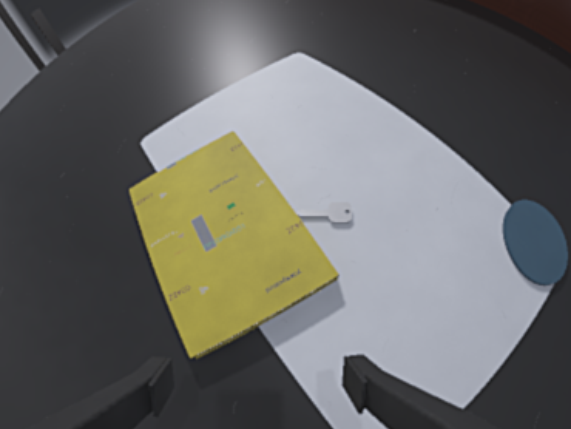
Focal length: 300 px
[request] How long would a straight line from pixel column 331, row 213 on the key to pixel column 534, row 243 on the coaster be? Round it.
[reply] Estimated: 8 inches.
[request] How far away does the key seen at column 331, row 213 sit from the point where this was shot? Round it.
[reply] 10 inches from the camera.
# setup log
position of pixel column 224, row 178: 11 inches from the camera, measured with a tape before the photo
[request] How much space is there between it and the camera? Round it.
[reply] The camera is 11 inches from pixel column 224, row 178.
